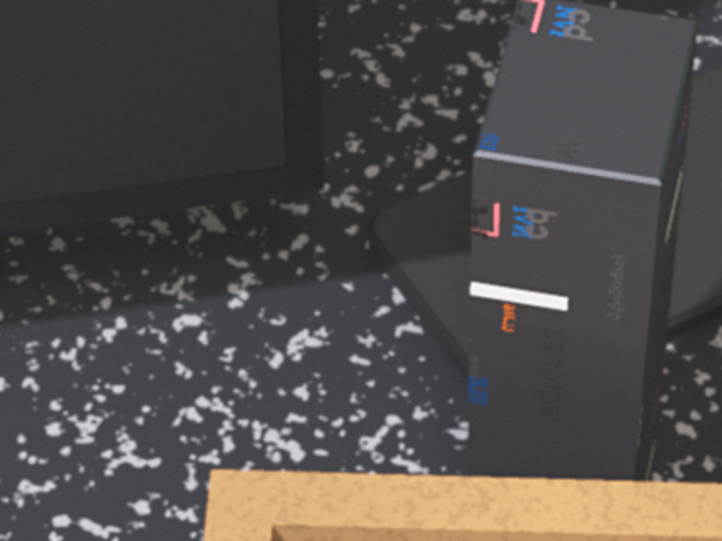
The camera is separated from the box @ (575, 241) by 576 mm.
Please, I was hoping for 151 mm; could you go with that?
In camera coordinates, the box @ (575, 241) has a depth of 576 mm.
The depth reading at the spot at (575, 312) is 592 mm.
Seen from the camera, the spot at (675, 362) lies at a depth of 774 mm.
